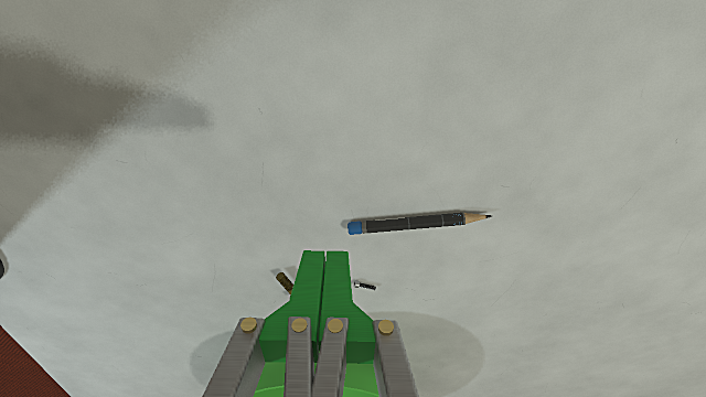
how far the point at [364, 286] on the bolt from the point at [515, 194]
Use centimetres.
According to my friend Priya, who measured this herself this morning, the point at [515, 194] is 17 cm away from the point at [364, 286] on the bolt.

17 cm.

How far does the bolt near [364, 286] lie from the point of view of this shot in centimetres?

36.7 cm.

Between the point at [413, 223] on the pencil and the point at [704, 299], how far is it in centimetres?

35 cm.

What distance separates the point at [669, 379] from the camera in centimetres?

50.5 cm.

